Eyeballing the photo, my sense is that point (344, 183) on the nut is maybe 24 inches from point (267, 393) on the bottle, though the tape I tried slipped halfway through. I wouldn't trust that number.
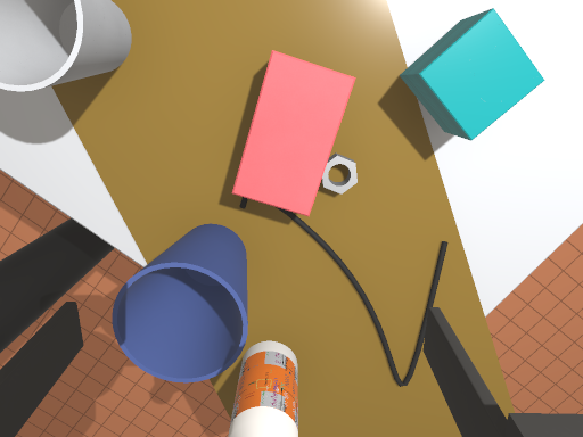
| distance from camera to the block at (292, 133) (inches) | 11.4 |
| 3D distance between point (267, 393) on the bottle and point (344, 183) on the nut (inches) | 6.5 |
